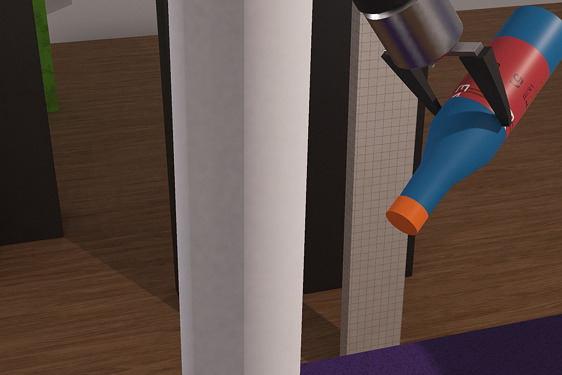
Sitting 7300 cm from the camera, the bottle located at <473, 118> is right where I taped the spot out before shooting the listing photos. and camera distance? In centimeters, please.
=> That 7300 cm doesn't fit this picture. I'd estimate 67.7 cm.
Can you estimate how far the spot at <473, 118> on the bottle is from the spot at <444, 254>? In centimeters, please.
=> Somewhere around 200 cm.
